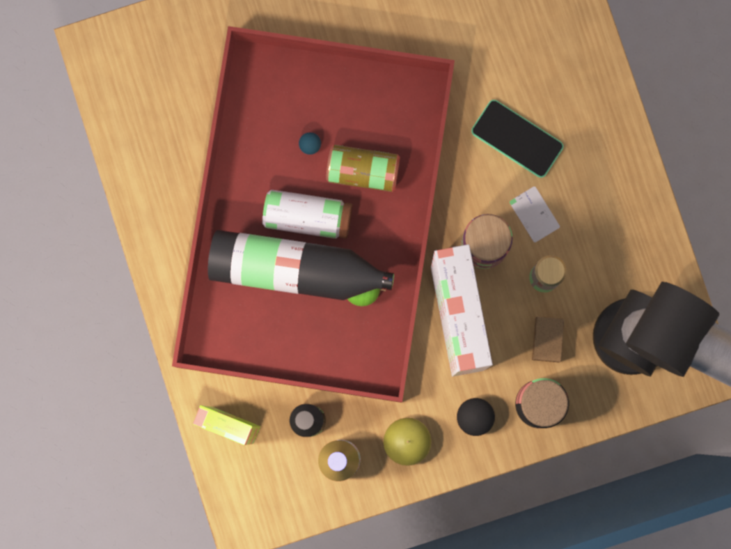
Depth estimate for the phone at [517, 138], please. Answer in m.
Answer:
3.07 meters
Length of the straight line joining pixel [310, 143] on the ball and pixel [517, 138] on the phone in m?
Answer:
0.37 meters
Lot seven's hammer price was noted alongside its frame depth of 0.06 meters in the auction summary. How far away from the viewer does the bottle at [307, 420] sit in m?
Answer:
2.86 meters
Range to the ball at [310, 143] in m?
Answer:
3.04 meters
